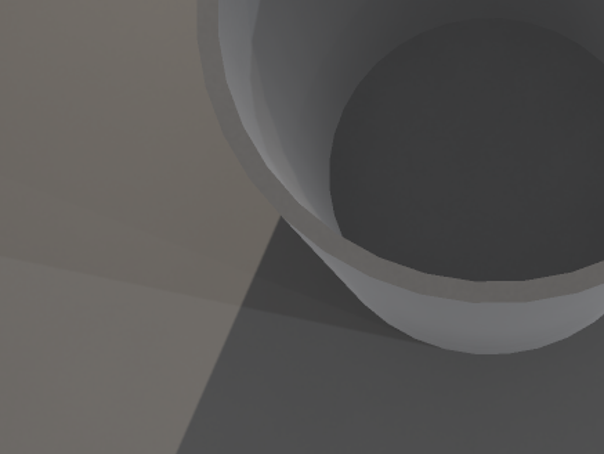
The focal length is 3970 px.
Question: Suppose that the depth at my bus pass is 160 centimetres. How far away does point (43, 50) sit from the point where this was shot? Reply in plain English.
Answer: The depth of point (43, 50) is 65.6 centimetres.

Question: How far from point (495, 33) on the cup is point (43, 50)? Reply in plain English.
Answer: The Euclidean distance from point (495, 33) on the cup to point (43, 50) measures 7.5 centimetres.

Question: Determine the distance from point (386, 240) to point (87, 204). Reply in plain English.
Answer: In the real scene, point (386, 240) and point (87, 204) are separated by 5 centimetres, point to point.

